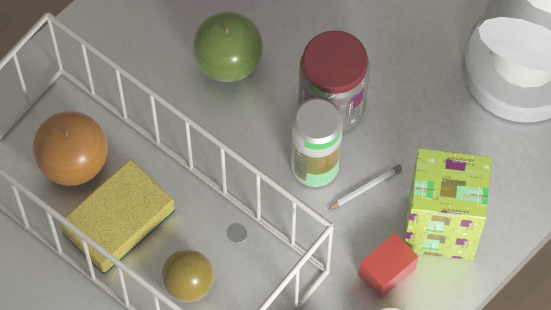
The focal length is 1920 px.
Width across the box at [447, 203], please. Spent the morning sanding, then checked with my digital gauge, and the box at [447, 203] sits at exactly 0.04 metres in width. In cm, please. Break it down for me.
Real size = 4.0 cm, as given
So the width is 4.0 cm.
